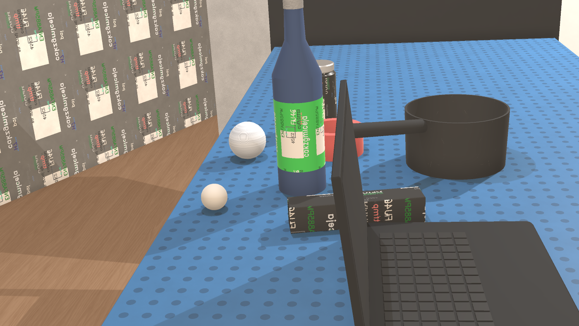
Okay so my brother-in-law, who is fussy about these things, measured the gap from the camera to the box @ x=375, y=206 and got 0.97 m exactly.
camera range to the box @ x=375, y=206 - 0.97 m.
